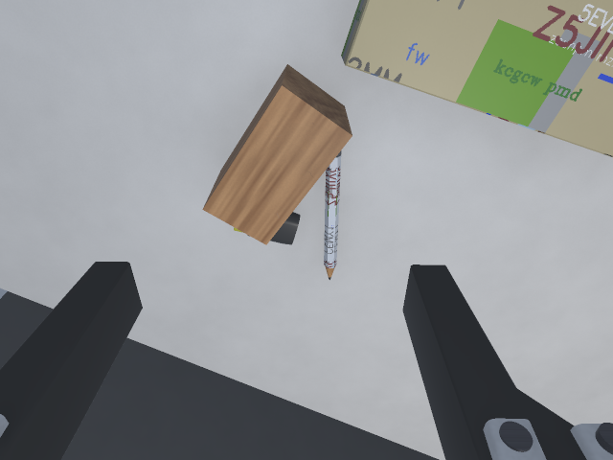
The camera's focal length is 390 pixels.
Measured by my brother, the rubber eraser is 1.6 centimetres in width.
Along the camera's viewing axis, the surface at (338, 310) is 32.5 centimetres out.
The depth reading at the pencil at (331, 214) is 26.5 centimetres.
